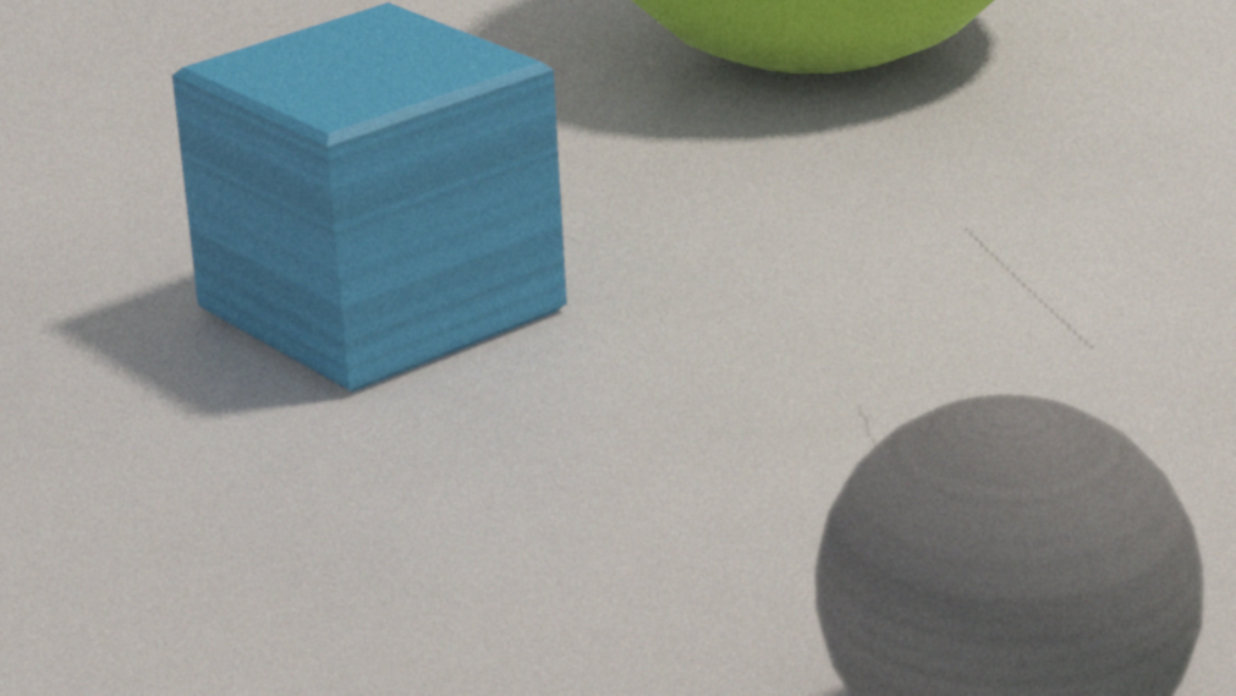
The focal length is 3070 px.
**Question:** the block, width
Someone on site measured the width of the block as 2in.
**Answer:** It's 2in.

